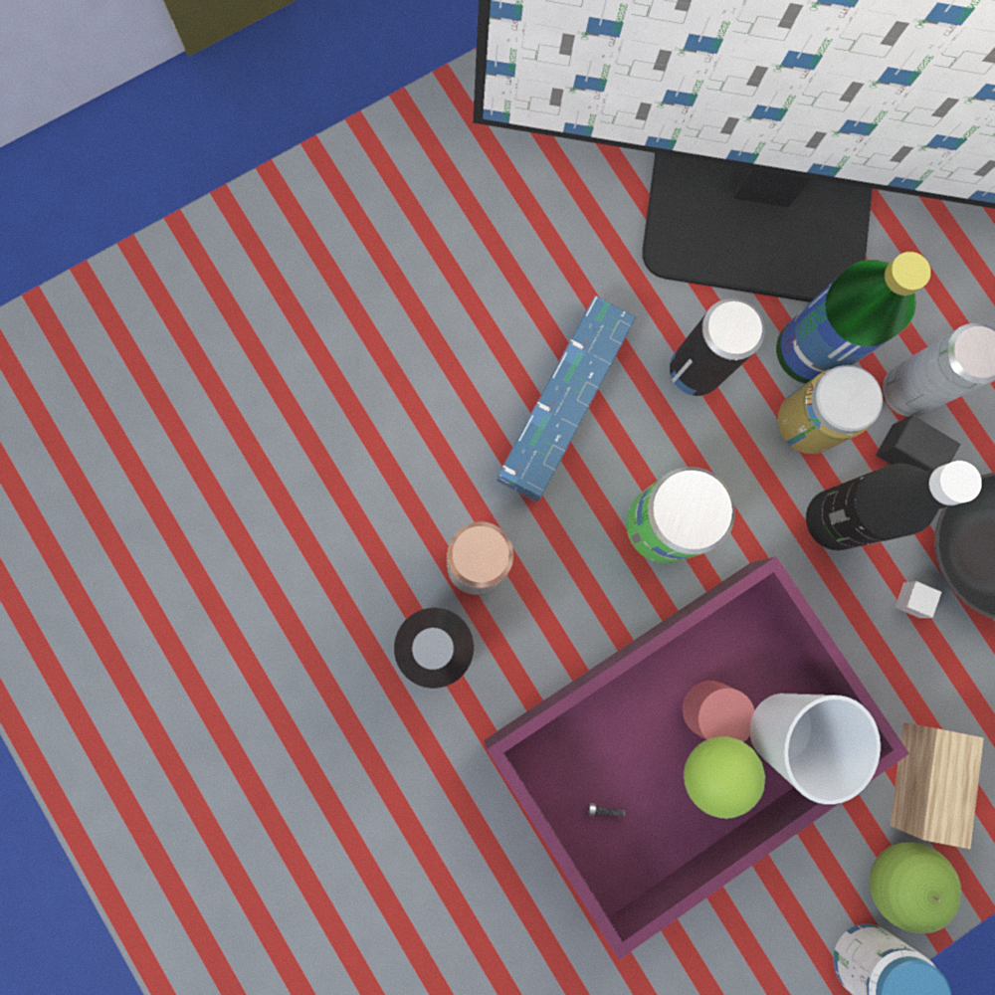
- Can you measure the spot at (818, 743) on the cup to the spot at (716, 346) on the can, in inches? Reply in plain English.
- A string stretched from the spot at (818, 743) on the cup to the spot at (716, 346) on the can would measure 13.9 inches.
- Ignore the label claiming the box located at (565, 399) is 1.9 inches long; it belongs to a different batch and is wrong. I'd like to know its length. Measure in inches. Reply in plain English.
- The longest visible dimension of the box located at (565, 399) is 7.8 inches.
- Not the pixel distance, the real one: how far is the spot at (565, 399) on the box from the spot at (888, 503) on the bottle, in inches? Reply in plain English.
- The spot at (565, 399) on the box and the spot at (888, 503) on the bottle are 11.6 inches apart.
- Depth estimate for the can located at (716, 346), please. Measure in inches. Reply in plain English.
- In camera coordinates, the can located at (716, 346) has a depth of 32.3 inches.
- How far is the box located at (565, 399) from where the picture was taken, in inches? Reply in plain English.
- In camera coordinates, the box located at (565, 399) has a depth of 35.7 inches.
